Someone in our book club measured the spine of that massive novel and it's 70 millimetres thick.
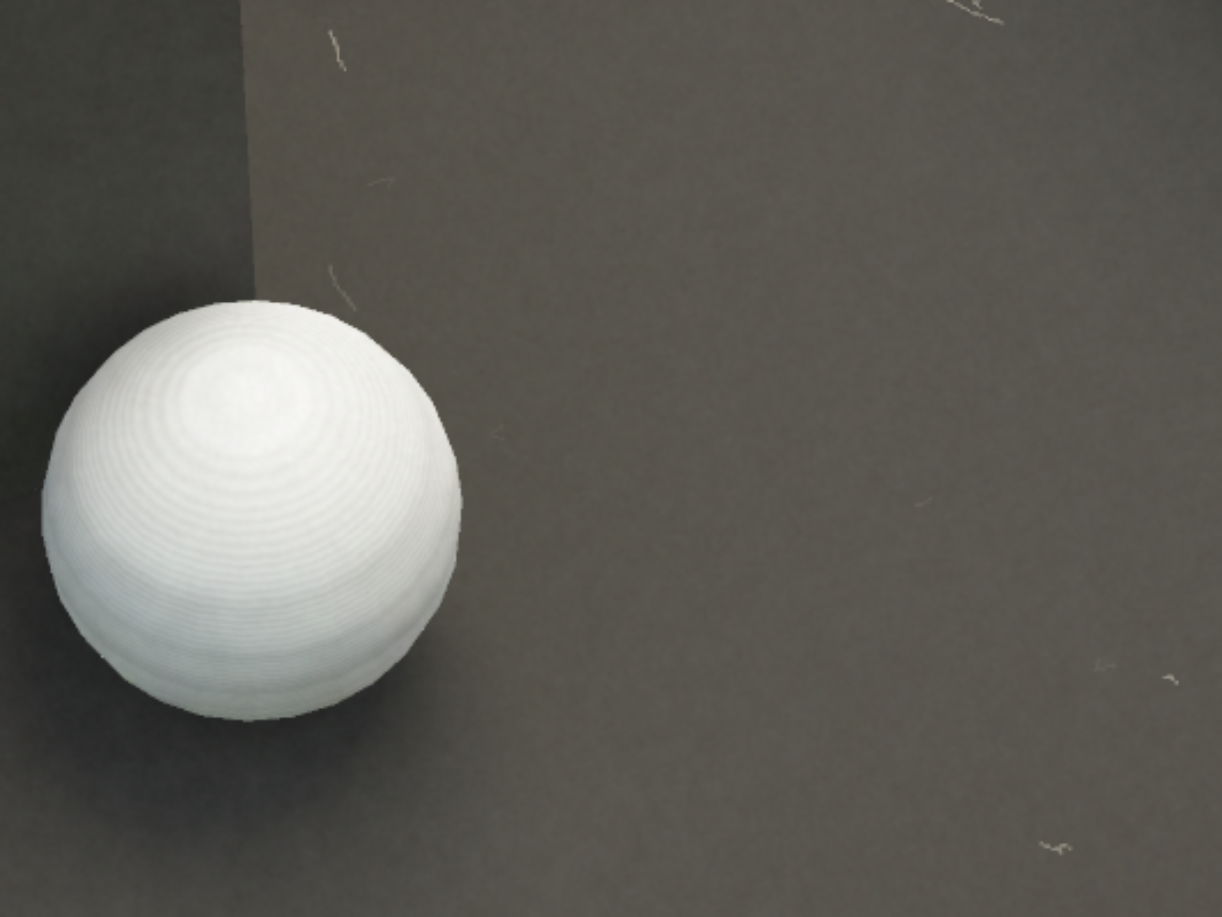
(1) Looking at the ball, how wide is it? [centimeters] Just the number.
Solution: 3.8
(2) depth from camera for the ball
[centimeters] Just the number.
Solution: 19.2
